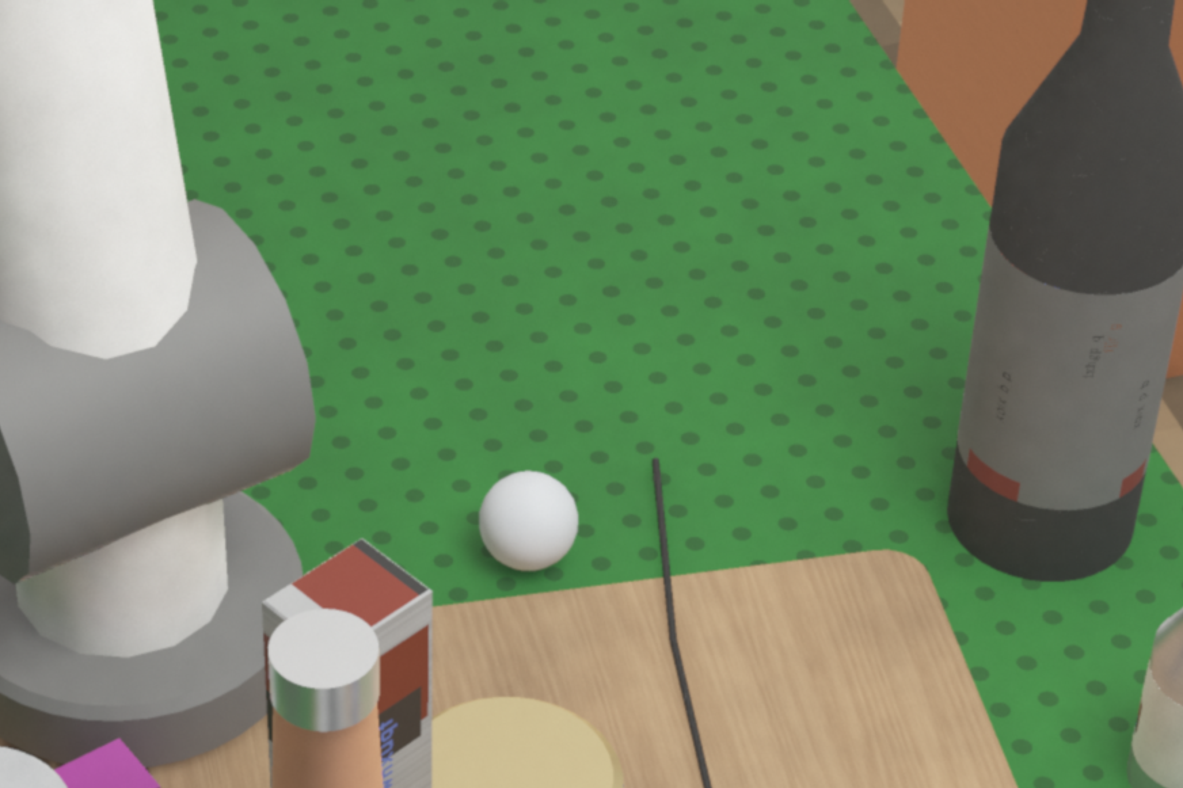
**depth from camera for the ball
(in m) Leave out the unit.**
1.33

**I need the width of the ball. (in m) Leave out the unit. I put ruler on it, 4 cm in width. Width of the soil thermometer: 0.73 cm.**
0.04

